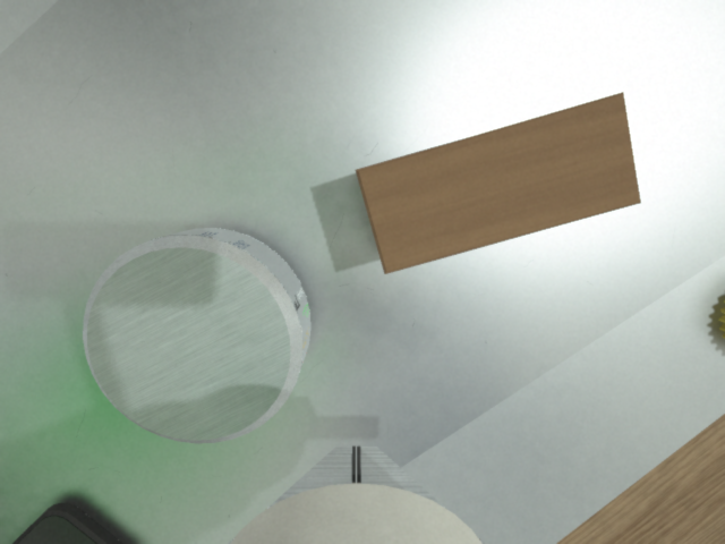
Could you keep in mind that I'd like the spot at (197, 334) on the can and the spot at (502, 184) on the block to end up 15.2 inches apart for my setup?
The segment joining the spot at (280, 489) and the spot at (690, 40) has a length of 10.5 inches.
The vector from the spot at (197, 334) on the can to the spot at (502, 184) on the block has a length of 4.8 inches.
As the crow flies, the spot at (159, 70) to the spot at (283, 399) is 5.6 inches.
